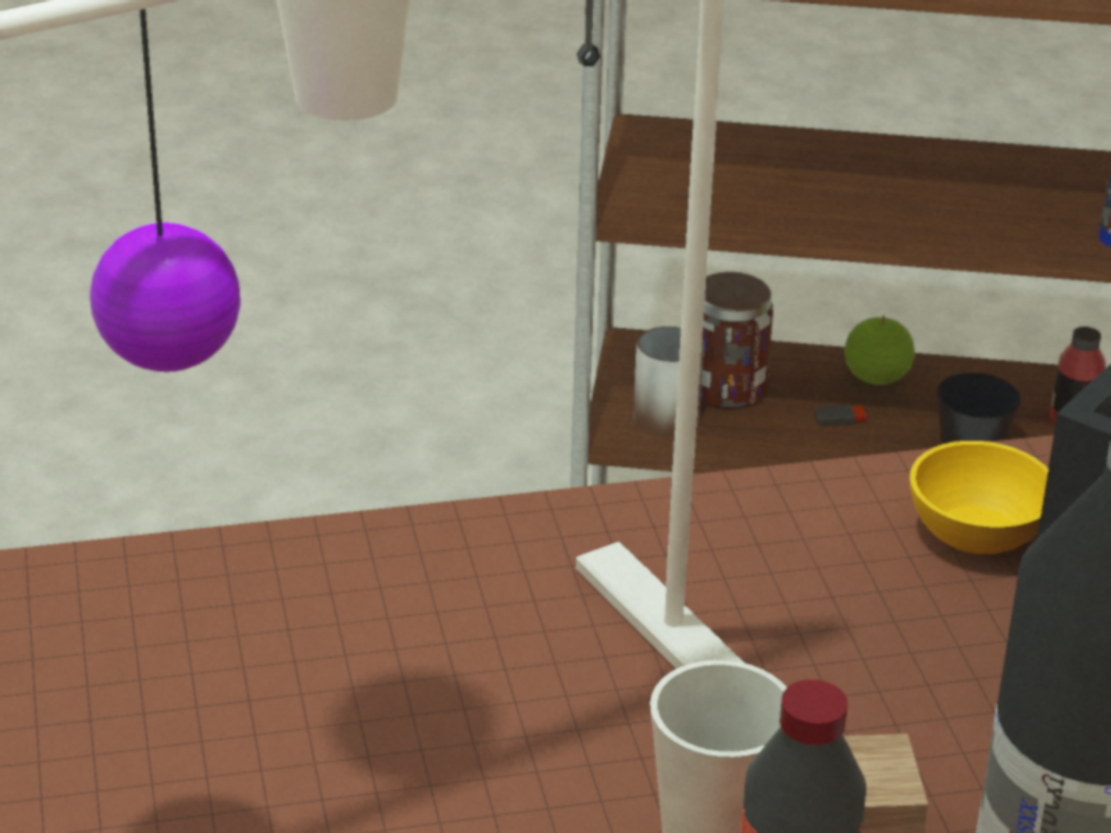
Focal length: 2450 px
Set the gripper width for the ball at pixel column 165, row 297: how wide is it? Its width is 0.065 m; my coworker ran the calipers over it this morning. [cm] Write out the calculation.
Physical size ≈ 6.5 cm, as given
So the width is 6.5 cm.
